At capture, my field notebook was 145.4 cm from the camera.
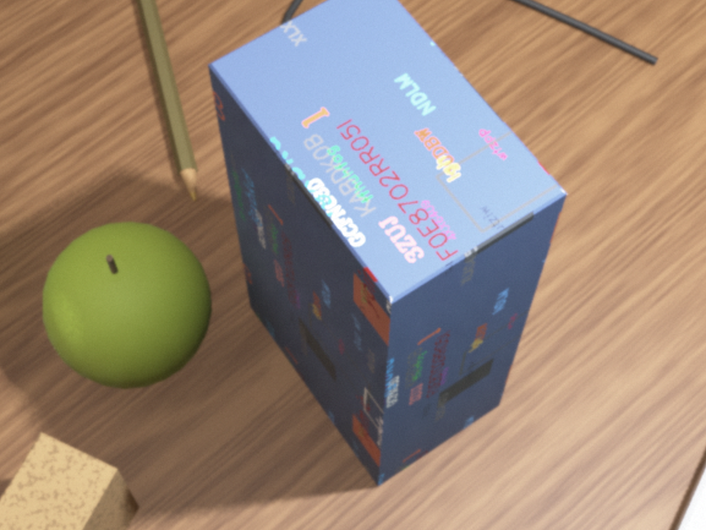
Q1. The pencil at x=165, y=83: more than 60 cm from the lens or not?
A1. No.

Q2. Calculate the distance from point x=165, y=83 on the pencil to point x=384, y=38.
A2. A straight line from point x=165, y=83 on the pencil to point x=384, y=38 would be 20.1 cm long.

